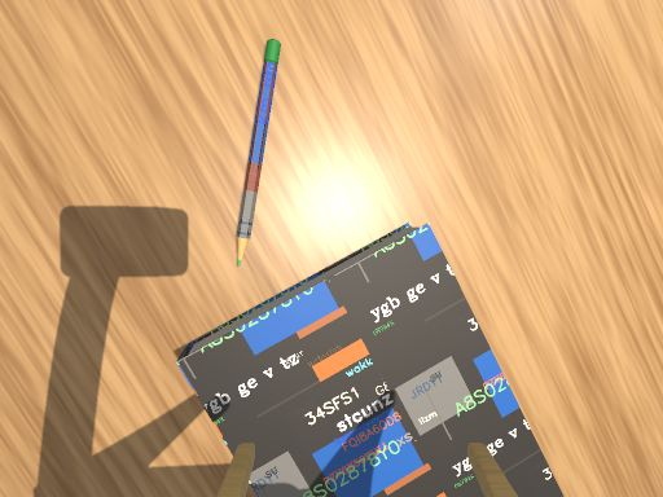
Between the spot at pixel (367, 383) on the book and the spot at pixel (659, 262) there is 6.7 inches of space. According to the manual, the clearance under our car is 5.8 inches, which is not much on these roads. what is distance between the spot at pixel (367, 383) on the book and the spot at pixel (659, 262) 6.7 inches
